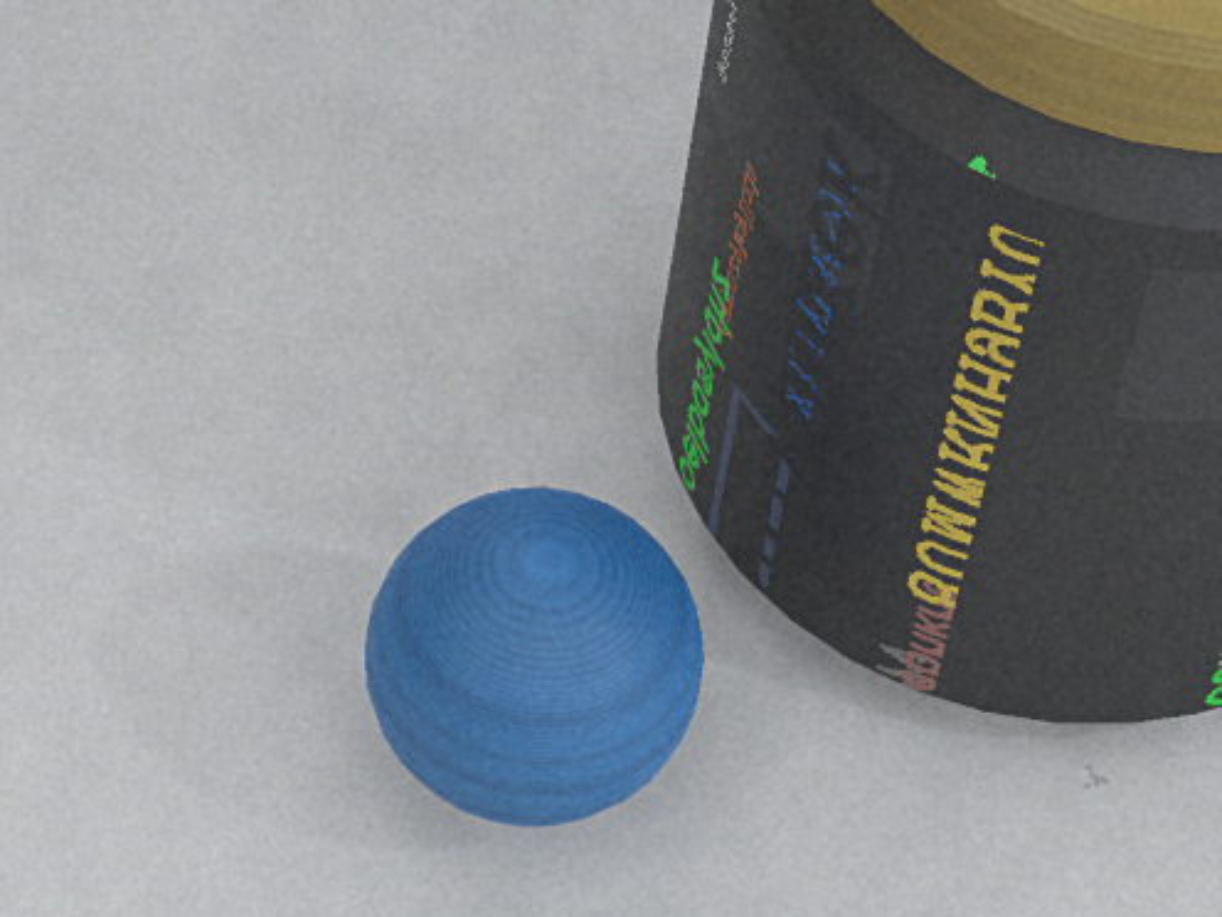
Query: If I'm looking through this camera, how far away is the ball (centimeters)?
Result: About 57.2 cm from the camera.
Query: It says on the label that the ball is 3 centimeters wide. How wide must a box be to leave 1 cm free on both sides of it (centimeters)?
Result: That comes to 5 cm.
